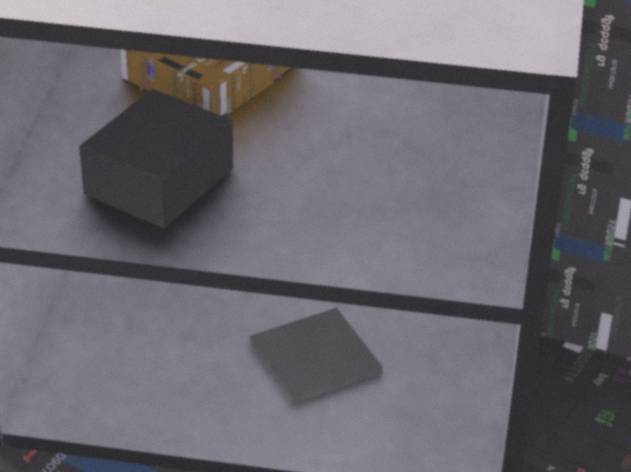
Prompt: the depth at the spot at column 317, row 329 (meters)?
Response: 1.105 m

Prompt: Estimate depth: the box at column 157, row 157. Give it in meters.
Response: 0.949 m

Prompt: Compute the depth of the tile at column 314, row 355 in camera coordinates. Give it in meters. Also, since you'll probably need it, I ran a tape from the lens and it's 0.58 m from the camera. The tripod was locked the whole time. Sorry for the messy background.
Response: 0.58 m

